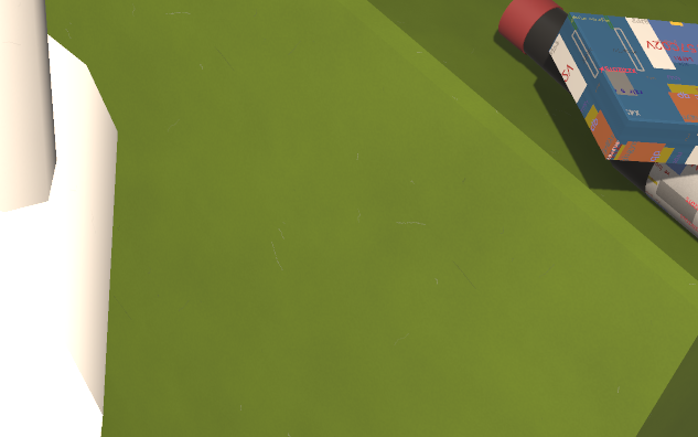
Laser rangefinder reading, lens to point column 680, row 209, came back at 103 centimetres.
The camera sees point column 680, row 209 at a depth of 103 centimetres.
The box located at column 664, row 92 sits 98 centimetres from the camera.
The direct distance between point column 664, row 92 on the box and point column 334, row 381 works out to 34 centimetres.
